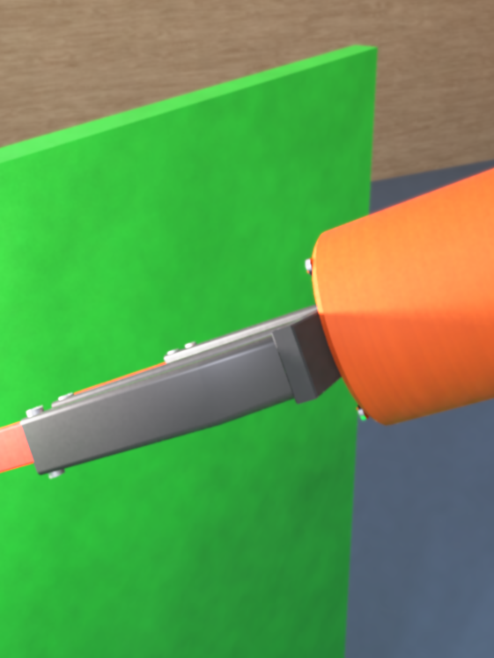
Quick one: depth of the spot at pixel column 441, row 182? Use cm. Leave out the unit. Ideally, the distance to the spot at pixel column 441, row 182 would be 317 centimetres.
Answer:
375
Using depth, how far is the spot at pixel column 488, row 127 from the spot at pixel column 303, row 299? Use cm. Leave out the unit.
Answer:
370
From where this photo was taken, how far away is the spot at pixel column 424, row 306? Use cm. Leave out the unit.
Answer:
19
